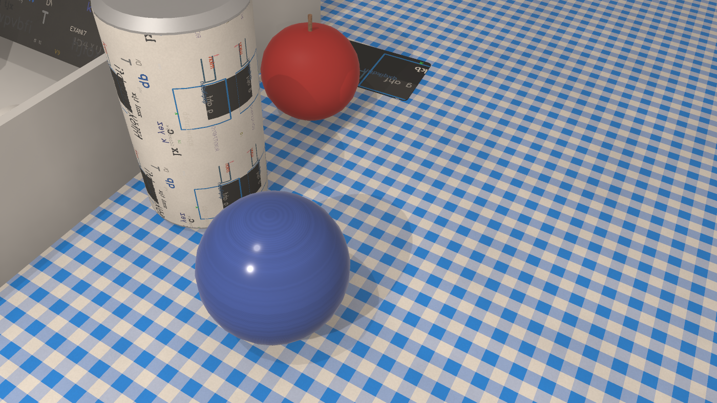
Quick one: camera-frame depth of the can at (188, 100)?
245 mm
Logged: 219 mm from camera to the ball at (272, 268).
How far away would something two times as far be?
438 mm
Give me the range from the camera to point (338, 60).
343 mm
